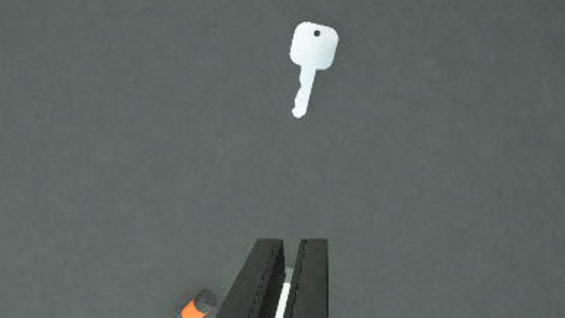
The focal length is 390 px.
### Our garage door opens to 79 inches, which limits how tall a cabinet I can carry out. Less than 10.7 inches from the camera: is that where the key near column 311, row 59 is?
Yes

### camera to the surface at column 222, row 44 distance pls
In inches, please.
8.7

